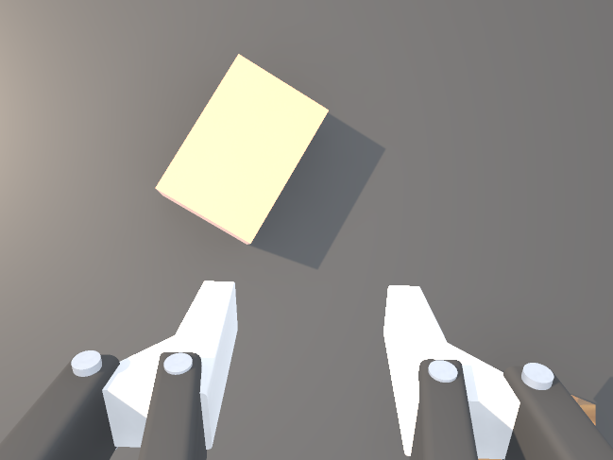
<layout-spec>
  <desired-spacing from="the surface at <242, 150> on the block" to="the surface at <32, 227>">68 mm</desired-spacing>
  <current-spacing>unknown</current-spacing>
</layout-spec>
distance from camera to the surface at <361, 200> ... 216 mm
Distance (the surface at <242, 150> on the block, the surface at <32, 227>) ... 85 mm
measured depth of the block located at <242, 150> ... 183 mm
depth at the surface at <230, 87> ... 183 mm
